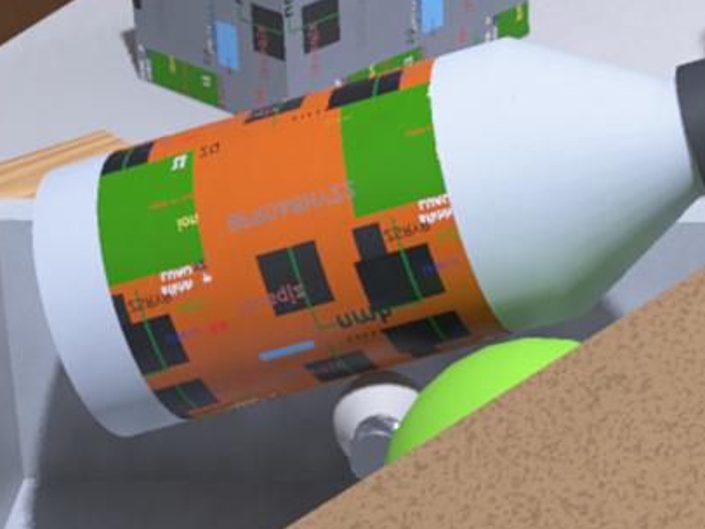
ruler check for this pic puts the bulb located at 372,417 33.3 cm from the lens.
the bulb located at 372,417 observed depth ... 33.3 cm
